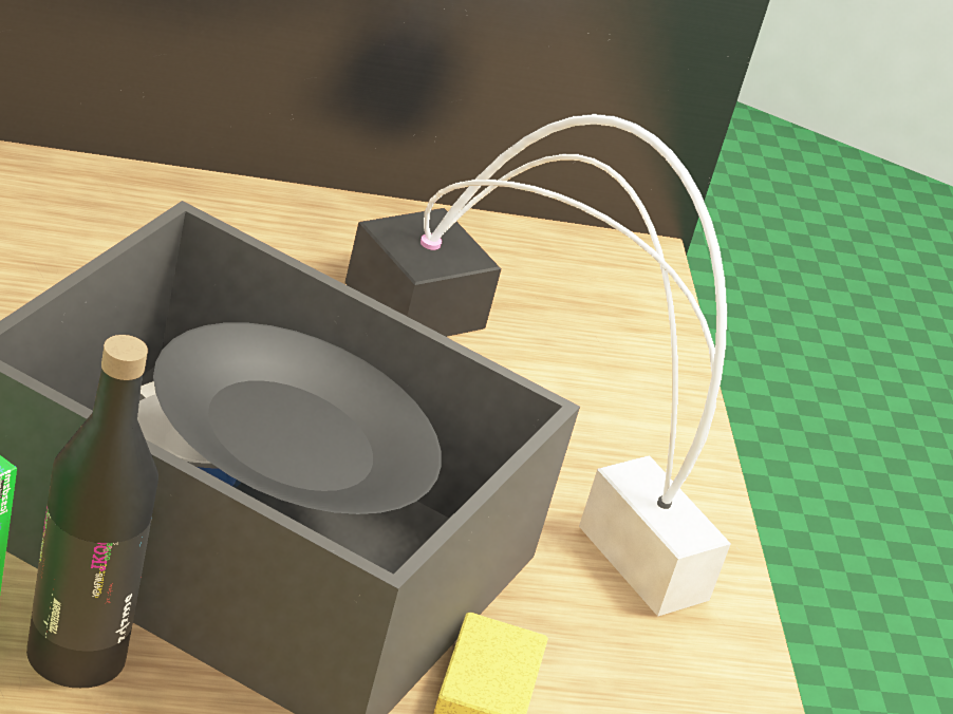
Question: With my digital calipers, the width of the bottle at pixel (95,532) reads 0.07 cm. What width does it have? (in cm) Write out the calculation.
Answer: 0.07 cm can't be right, so I'll go by the picture.
Depth ≈ 174.7 cm
Endpoints: (47, 502), (150, 520)
Span in the image = √((150 - 47)² + (520 - 502)²) = 105 px
Focal length ≈ 2390 px
Actual span = depth · span in the image / focal length = 174.7 · 105 / 2390 = 7.7 cm
